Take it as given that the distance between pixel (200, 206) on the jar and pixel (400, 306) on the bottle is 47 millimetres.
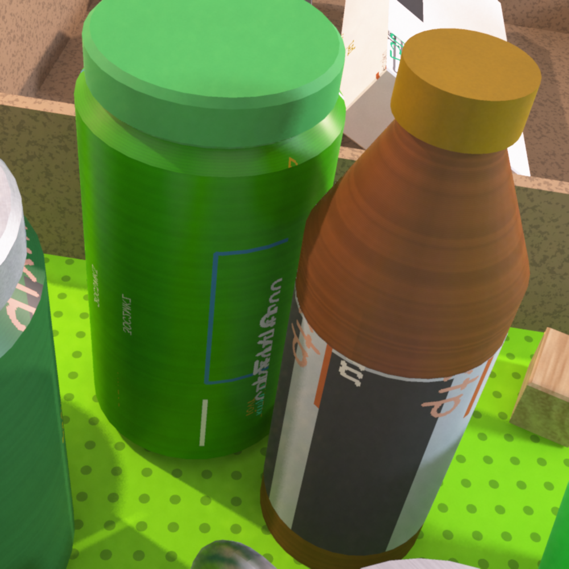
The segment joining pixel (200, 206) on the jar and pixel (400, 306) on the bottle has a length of 47 millimetres.
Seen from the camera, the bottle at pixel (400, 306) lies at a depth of 152 millimetres.
